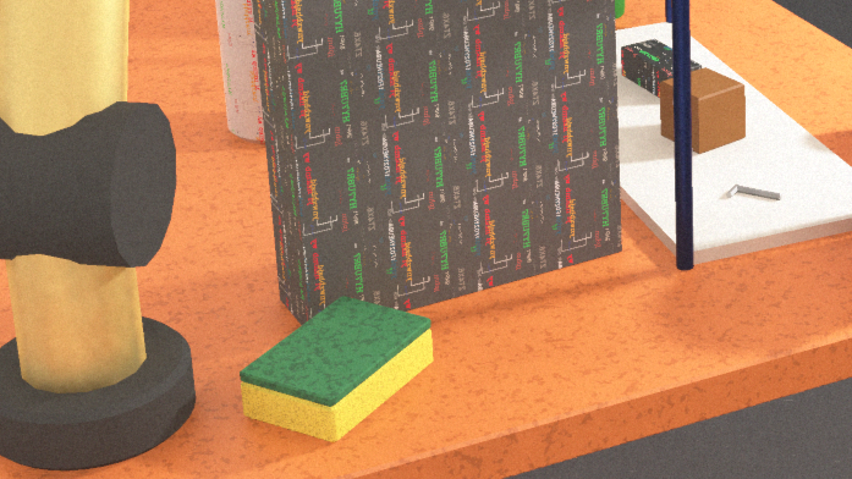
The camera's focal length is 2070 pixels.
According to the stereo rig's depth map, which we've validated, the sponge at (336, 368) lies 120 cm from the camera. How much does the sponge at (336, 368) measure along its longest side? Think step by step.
Distance ≈ 120.0 cm, as given
Opposite edges: (266, 422), (412, 314)
Size in the image = √((412 − 266)² + (422 − 314)²) = 182 px
True size = distance × size in the image ÷ focal length = 120.0 × 182 ÷ 2070 = 10.6 cm
